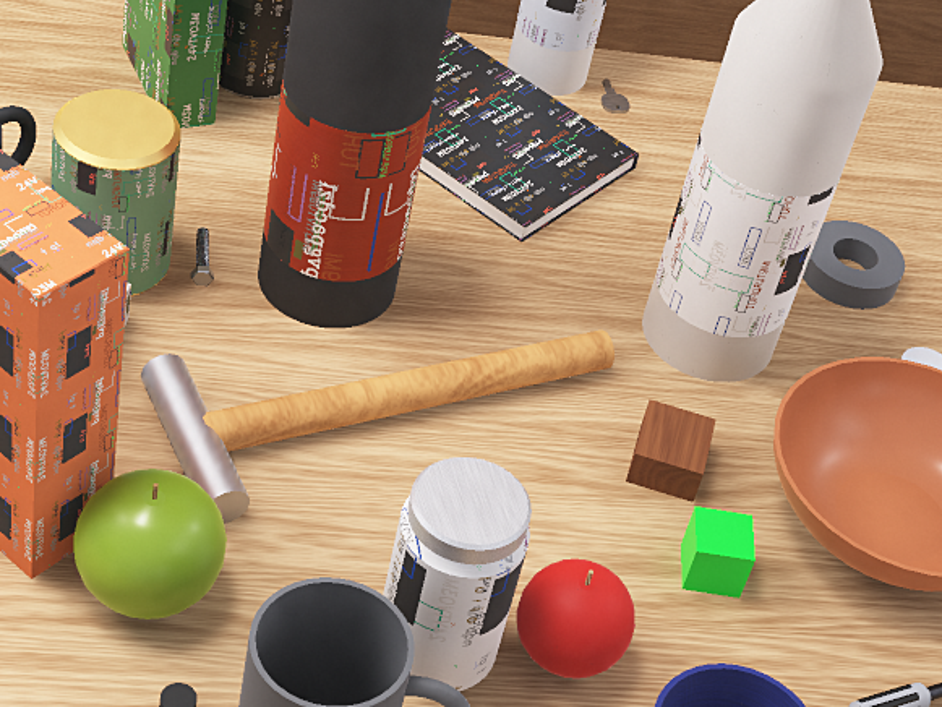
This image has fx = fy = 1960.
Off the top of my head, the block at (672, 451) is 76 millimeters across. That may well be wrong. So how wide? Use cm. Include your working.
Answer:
Distance from the camera ≈ 115.9 cm
Endpoints: (638, 440), (706, 461)
Size in the image = √((706 − 638)² + (461 − 440)²) = 71 px
Physical size = distance from the camera × size in the image ÷ focal length = 115.9 × 71 ÷ 1960 = 4.2 cm
